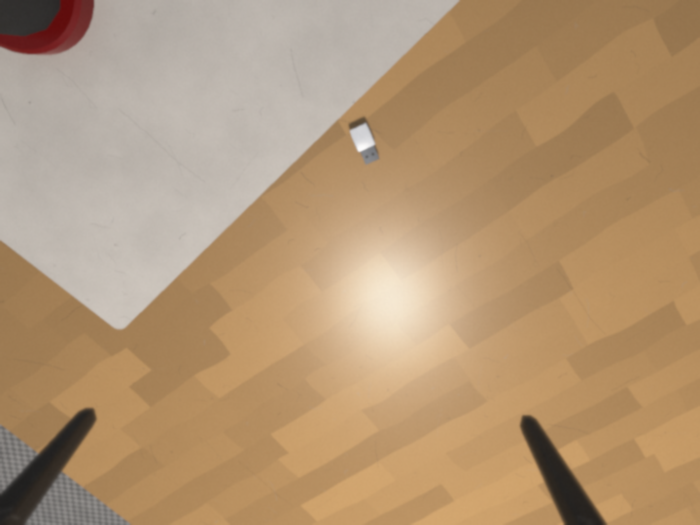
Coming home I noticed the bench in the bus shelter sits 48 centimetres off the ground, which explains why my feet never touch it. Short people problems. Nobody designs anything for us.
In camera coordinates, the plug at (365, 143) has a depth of 36.3 centimetres.
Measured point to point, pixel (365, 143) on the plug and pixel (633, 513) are 52 centimetres apart.
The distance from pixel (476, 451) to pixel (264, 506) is 24.6 centimetres.
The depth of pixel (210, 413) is 47.6 centimetres.
